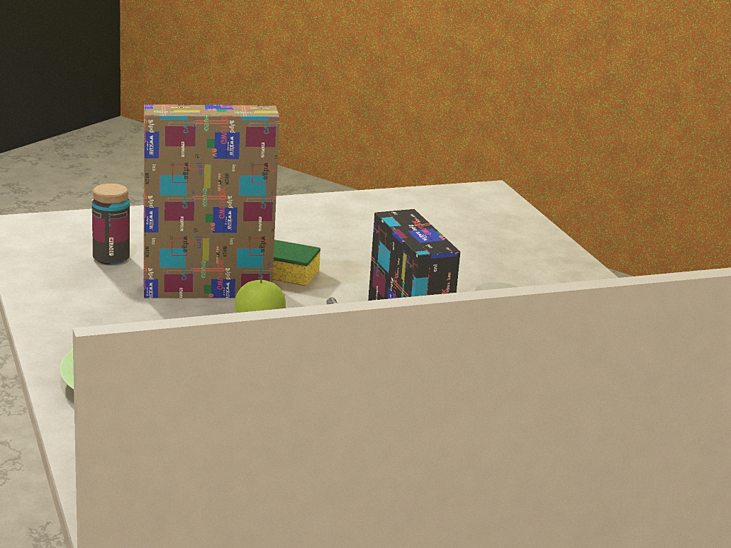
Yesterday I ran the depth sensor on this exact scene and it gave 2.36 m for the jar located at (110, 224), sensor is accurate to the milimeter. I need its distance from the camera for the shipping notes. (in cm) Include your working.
Distance from the camera ≈ 236.0 cm, as given
No estimate is needed, so the answer is 236.0 cm.
